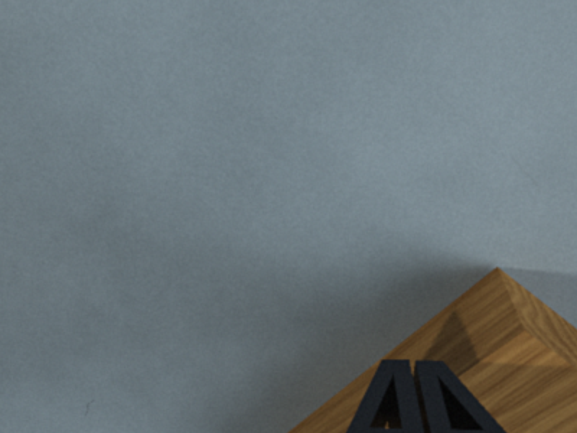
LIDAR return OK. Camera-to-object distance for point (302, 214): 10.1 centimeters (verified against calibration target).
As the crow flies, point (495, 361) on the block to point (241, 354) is 5.5 centimeters.
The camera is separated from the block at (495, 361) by 9.3 centimeters.
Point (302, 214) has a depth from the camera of 10.1 centimeters.
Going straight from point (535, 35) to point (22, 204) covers 9.6 centimeters.
